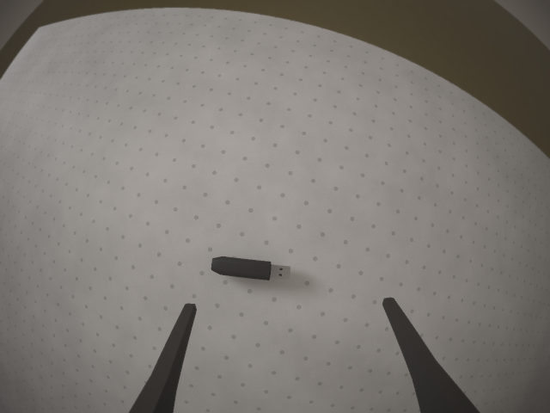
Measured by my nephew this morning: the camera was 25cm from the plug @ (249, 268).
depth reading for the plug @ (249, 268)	25cm
